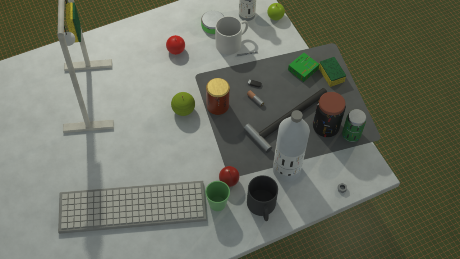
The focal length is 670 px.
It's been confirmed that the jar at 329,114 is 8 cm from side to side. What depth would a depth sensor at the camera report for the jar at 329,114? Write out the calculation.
Physical span ≈ 8.0 cm (your figure)
Opposite edges: (316, 110), (342, 118)
Span in pixels = √((342 - 316)² + (118 - 110)²) = 27 px
Distance from the camera = focal length × physical span / span in pixels = 670 × 8.0 / 27 = 198.5 cm
